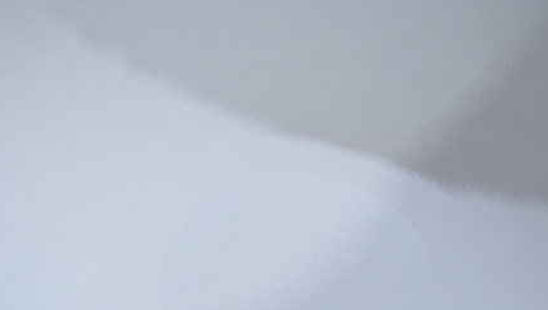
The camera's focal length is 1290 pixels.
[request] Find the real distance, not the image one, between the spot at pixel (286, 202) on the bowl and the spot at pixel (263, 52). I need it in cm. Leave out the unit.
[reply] 4.3
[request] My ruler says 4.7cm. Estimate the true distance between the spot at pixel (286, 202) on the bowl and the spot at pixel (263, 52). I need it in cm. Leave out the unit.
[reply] 4.7
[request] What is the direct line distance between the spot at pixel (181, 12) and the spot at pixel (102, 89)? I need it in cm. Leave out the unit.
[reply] 3.3
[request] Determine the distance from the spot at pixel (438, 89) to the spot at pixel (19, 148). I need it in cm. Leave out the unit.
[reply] 12
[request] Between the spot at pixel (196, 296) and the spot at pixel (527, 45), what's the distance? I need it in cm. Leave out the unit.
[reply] 11.5
